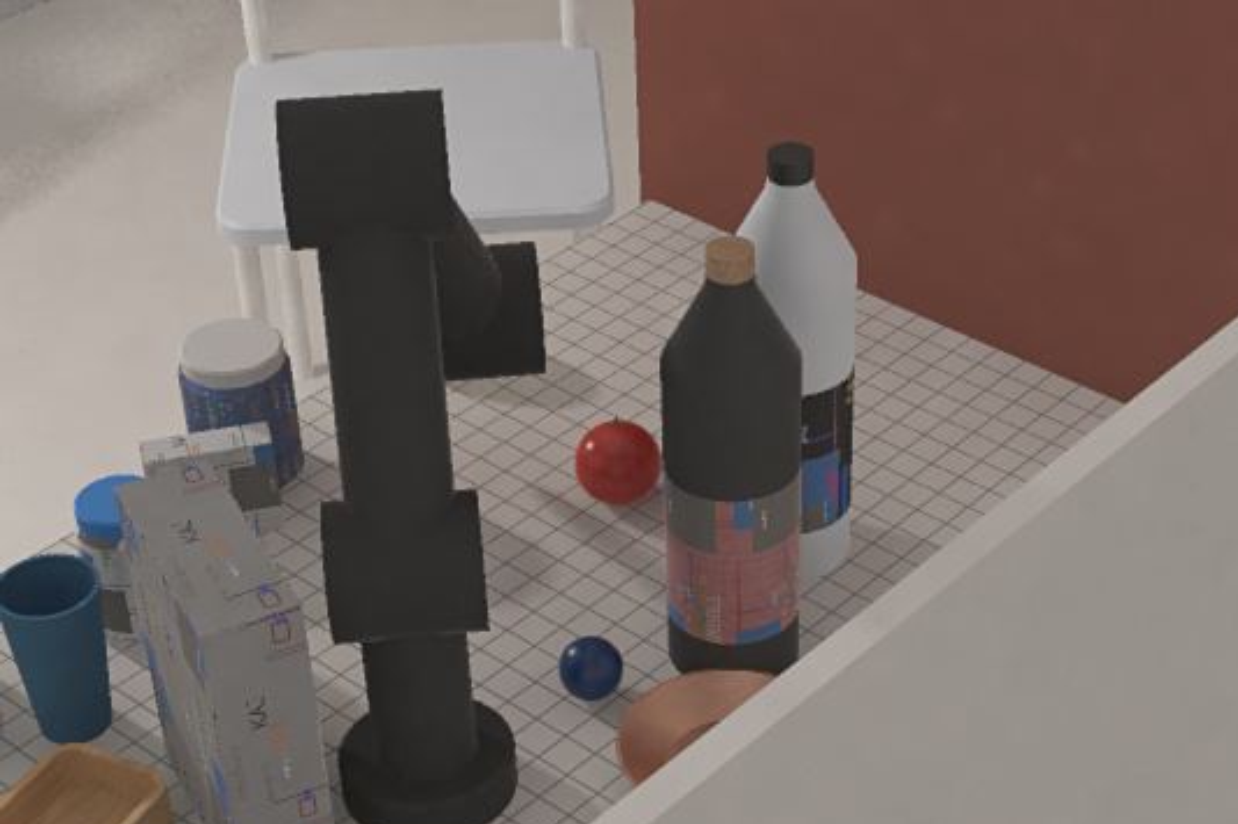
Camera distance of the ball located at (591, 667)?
That's 1.61m.

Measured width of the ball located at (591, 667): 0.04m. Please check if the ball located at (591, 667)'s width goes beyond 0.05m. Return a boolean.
false

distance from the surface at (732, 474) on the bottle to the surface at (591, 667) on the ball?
0.16m

